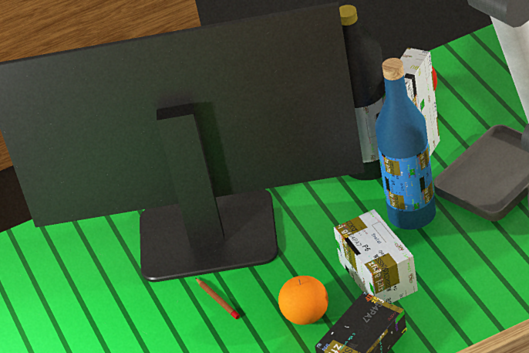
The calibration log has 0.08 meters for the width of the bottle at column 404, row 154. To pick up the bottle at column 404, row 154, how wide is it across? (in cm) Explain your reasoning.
Real size ≈ 8.0 cm (given)
Answer: 8.0 cm
